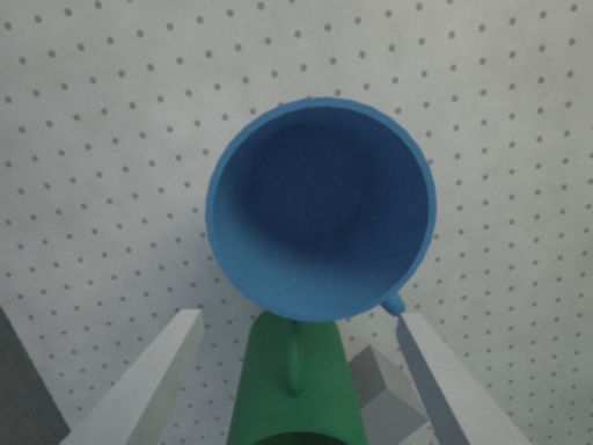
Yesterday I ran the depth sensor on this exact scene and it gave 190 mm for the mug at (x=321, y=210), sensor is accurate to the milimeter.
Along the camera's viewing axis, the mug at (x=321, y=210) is 190 mm out.
